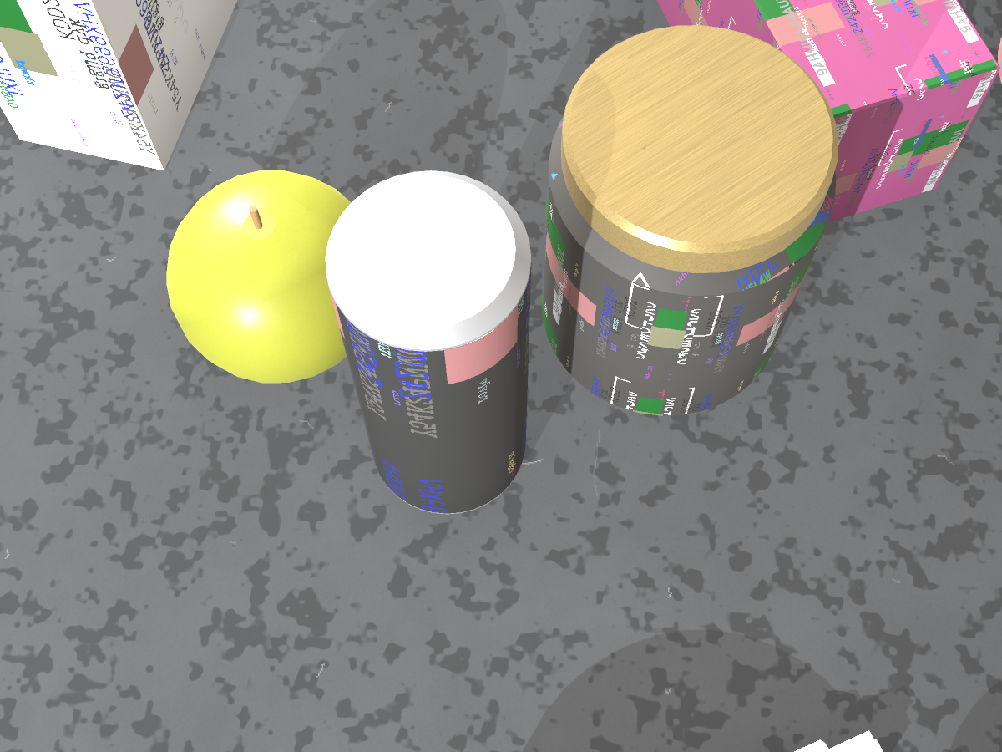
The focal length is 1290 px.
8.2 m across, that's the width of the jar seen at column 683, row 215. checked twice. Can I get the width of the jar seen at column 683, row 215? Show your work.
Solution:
8.2 m can't be right, so I'll go by the picture.
Depth ≈ 38.5 cm
Opposite edges: (548, 166), (807, 270)
Span in pixels = √((807 − 548)² + (270 − 166)²) = 279 px
Physical span = depth × span in pixels / focal length = 38.5 × 279 / 1290 = 8.3 cm
